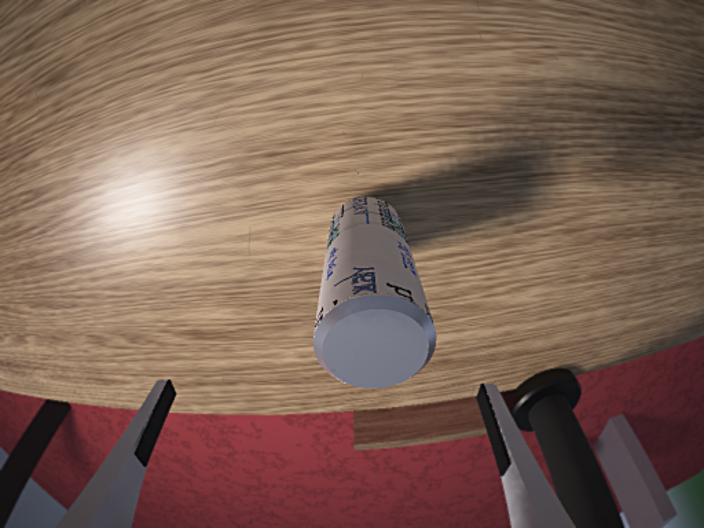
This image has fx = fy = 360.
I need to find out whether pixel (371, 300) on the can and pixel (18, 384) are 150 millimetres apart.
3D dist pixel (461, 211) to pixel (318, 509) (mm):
2738
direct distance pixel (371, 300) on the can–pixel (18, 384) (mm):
618
